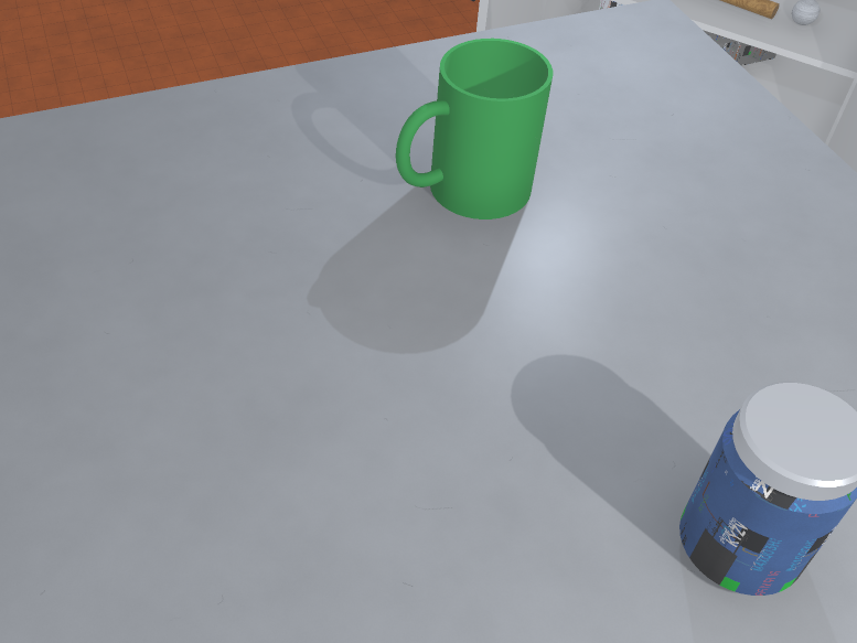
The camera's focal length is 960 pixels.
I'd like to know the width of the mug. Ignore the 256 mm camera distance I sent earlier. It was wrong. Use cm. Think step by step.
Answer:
Distance from the camera ~ 65.2 cm
Edge pixels: (411, 114), (541, 138)
Apparent size = sqrt((541 - 411)**2 + (138 - 114)**2) = 132 px
Real size = distance from the camera * apparent size / focal length = 65.2 * 132 / 960 = 9.0 cm
